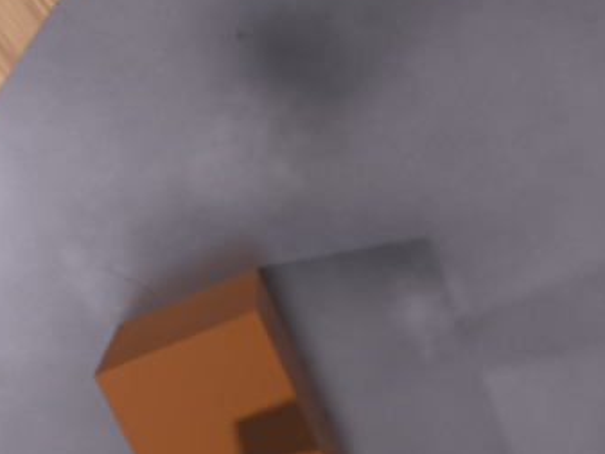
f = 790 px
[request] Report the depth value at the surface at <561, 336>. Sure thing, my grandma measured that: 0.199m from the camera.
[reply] The depth is 0.199m.
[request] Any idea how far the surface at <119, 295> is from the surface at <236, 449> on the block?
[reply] 0.049m
